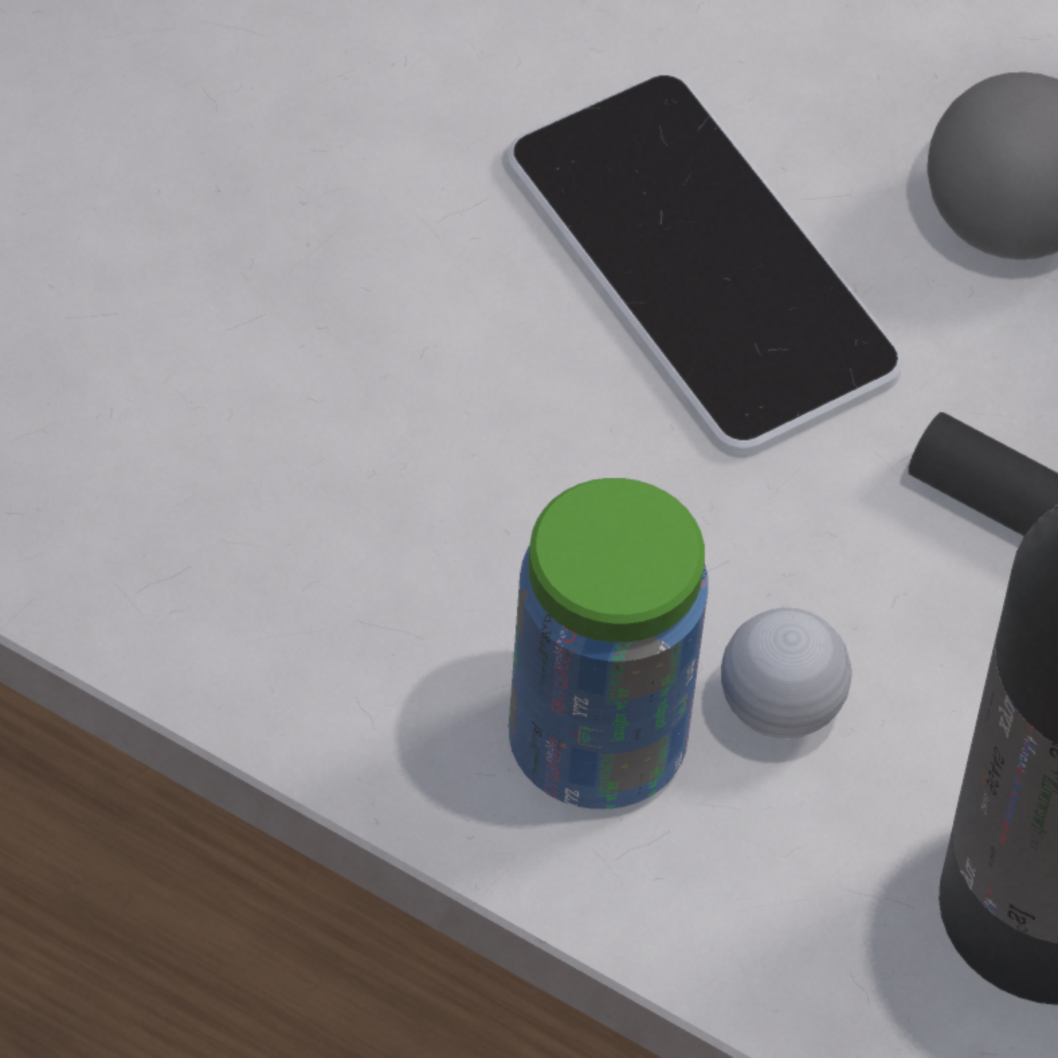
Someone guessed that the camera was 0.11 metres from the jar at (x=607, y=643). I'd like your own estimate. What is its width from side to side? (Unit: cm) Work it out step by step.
Depth ≈ 151.4 cm
Opposite edges: (516, 631), (698, 655)
Apparent size = √((698 - 516)² + (655 - 631)²) = 184 px
Focal length ≈ 4760 px
Actual size = depth × apparent size / focal length = 151.4 × 184 / 4760 = 5.9 cm
